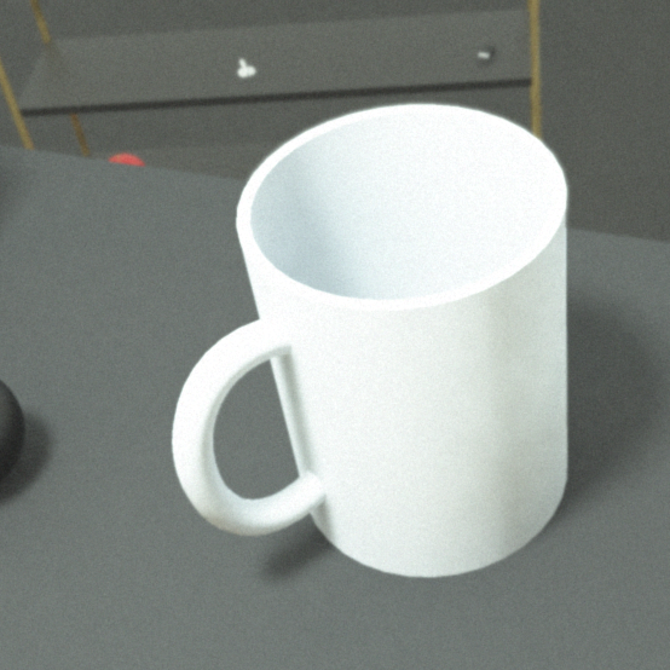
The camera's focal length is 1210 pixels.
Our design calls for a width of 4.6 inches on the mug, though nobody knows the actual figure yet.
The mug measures 3.5 inches across.
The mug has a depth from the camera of 11.7 inches.
